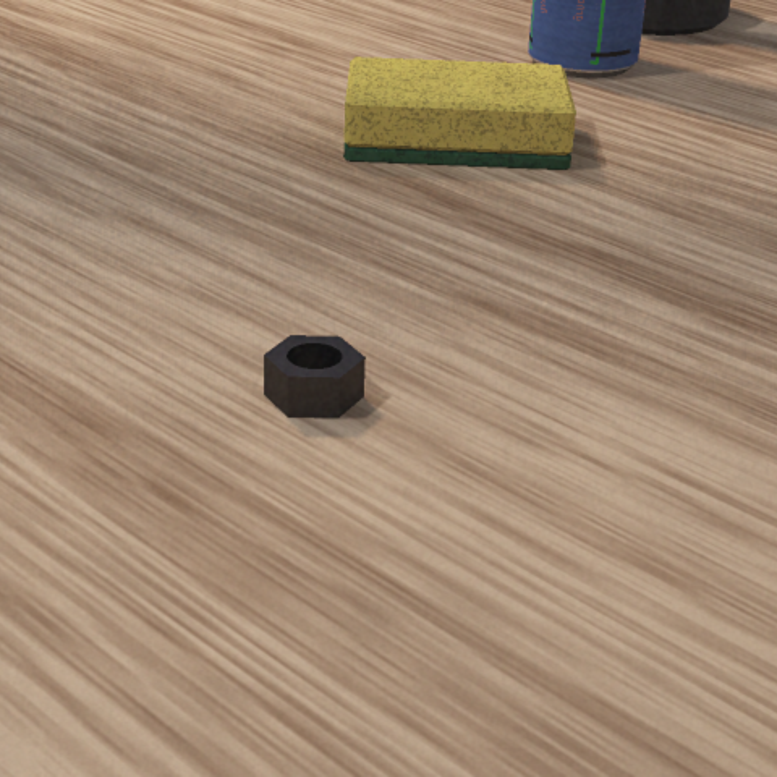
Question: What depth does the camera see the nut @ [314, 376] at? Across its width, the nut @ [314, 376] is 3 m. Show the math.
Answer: 3 m can't be right, so I'll go by the picture.
True span ≈ 2.9 cm
Opposite edges: (263, 374), (362, 378)
Span in pixels = √((362 − 263)² + (378 − 374)²) = 99 px
Focal length ≈ 1530 px
Depth = focal length × true span / span in pixels = 1530 × 2.9 / 99 = 44.8 cm
